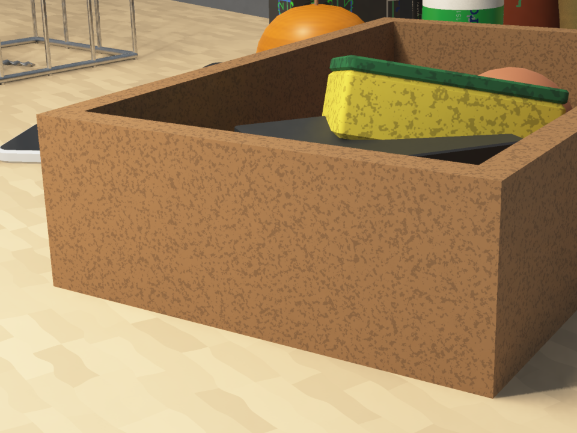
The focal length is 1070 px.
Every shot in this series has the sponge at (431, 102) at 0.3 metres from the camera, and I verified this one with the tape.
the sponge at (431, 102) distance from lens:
0.3 metres
